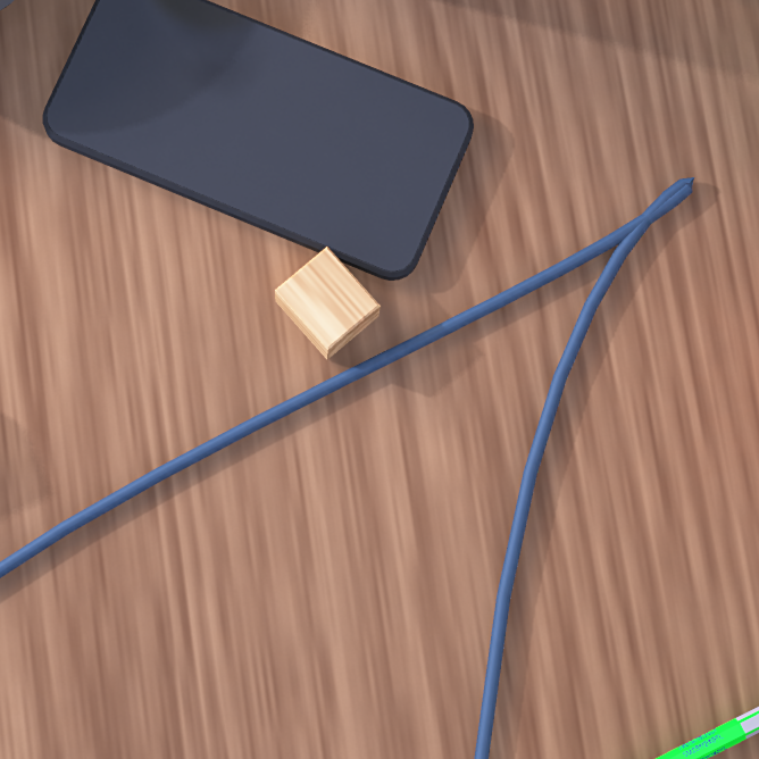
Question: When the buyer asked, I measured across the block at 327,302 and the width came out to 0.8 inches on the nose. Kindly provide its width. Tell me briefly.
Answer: 0.8 inches, as you mentioned.

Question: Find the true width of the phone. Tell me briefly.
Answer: 2.1 inches

